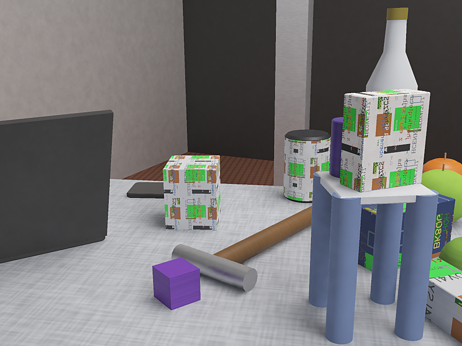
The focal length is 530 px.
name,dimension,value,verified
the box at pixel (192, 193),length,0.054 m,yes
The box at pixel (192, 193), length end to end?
0.054 m
